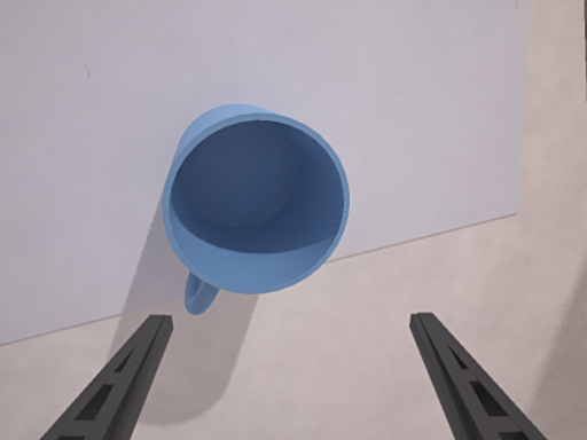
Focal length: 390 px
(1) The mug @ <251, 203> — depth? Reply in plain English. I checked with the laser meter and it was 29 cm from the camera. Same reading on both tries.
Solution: The distance between the lens and the mug @ <251, 203> is 29 cm.
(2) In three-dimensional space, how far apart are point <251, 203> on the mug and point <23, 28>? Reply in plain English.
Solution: As the crow flies, point <251, 203> on the mug to point <23, 28> is 17.2 cm.
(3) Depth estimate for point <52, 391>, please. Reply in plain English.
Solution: The depth at point <52, 391> is 30.8 cm.
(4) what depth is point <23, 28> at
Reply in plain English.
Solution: Measured from the camera, point <23, 28> is 22.9 cm away.
